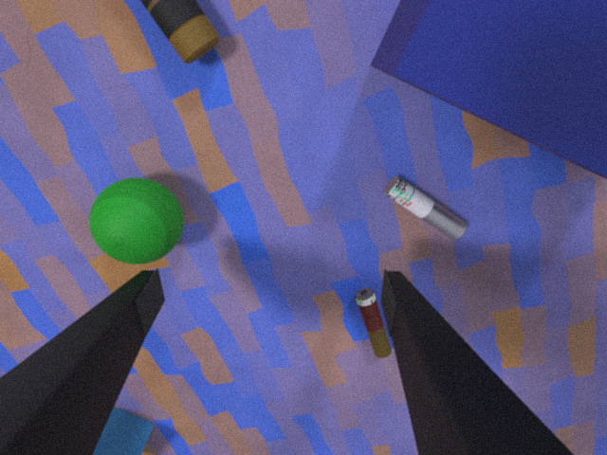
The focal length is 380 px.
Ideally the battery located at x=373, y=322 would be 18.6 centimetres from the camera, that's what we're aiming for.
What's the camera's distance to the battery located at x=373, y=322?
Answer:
21.1 centimetres
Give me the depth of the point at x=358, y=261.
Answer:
20.6 centimetres
